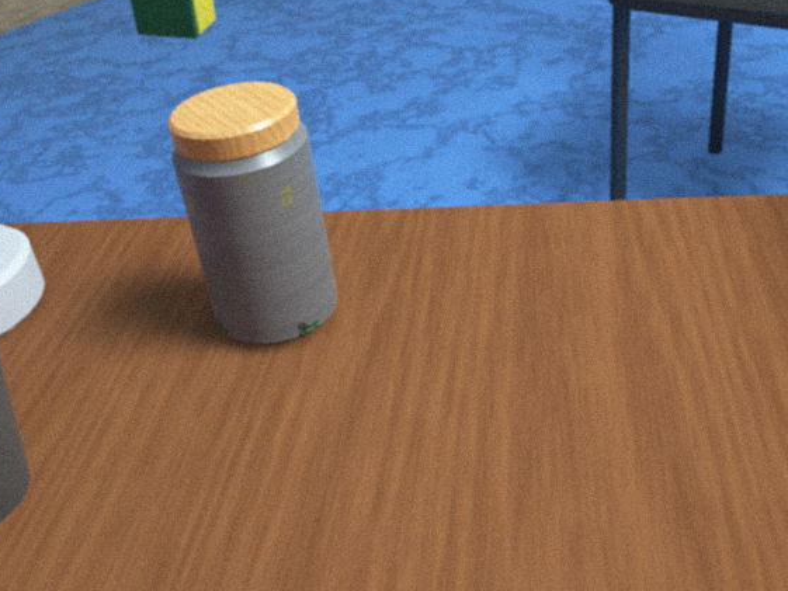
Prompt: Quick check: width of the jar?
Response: 66 mm

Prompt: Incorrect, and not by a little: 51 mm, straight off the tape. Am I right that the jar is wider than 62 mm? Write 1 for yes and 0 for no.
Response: 0

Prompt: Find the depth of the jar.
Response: 331 mm

